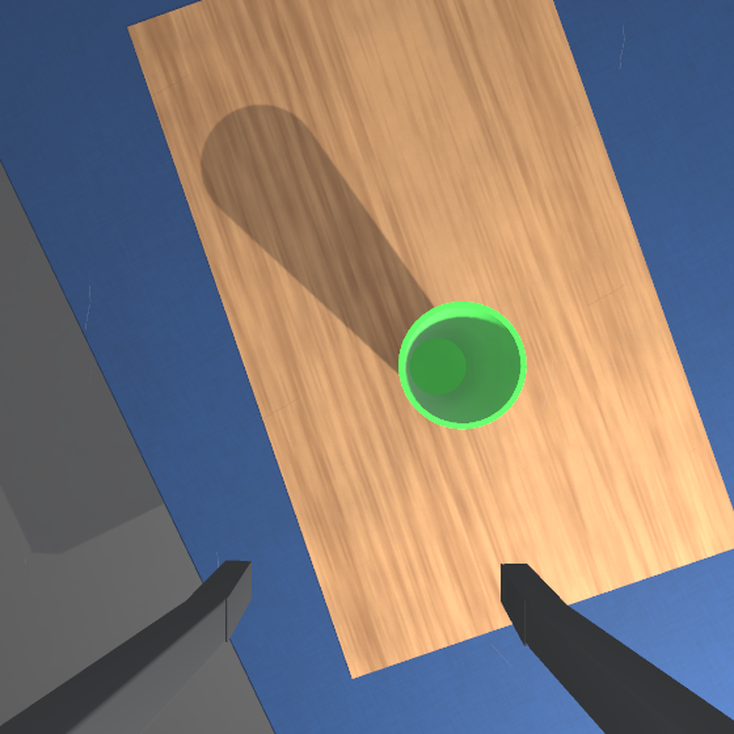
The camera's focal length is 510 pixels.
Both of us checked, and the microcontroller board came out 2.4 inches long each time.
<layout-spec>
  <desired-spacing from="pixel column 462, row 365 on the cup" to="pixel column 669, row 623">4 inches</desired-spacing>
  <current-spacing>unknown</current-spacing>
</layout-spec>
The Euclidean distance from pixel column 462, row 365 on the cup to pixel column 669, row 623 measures 9.4 inches.
